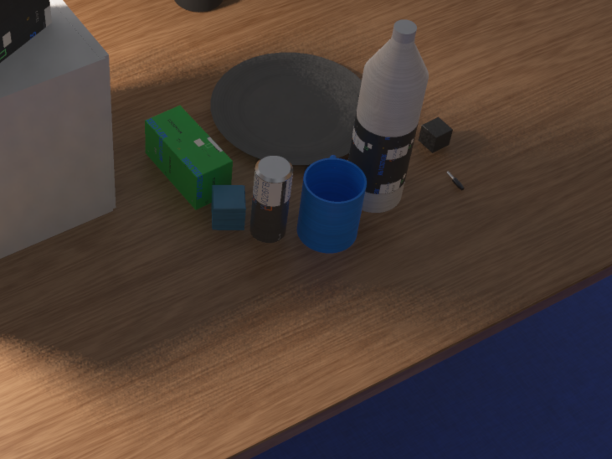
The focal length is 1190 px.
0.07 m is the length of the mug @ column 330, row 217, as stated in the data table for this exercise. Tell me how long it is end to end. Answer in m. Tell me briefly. That's given as 0.07 m.
